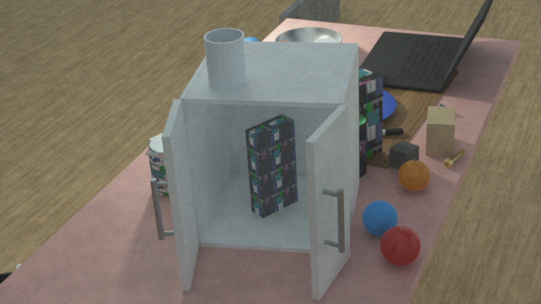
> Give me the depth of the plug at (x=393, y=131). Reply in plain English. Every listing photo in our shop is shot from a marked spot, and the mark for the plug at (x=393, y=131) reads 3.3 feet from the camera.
That's 3.3 feet.
